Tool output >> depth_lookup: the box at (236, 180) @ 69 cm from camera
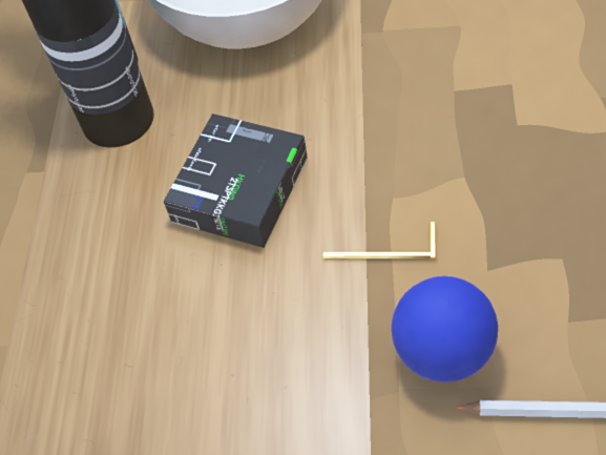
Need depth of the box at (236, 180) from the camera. 69 cm
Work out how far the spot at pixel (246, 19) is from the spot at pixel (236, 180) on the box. 13.1 cm
